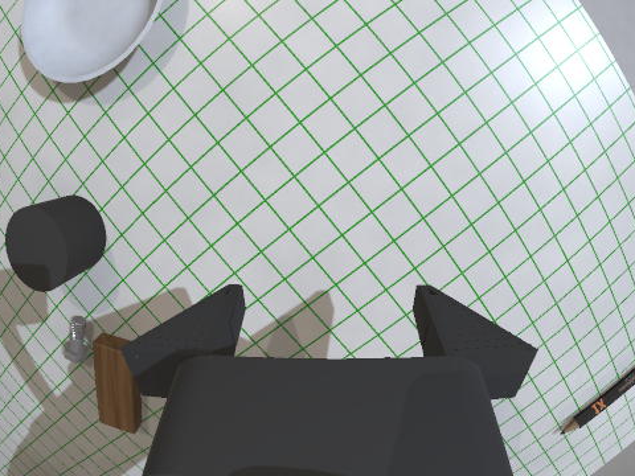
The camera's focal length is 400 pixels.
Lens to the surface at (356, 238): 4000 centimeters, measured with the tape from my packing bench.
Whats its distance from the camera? About 21.1 centimeters, going by the photo. Is 4000 centimeters a typo?
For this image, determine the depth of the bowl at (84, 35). 18.3 centimeters
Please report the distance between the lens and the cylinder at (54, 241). 17.3 centimeters
